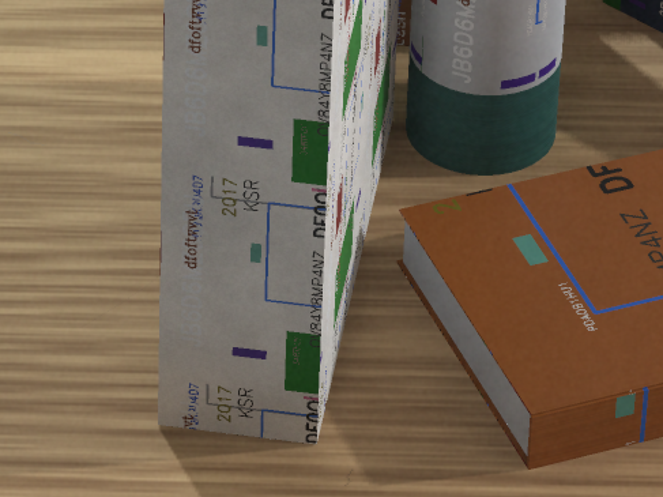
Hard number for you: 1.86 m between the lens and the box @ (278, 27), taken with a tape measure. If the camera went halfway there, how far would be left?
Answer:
Going by the figure you gave, it's 0.93 m.
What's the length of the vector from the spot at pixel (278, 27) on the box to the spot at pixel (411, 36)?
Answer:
It comes to 0.24 m.
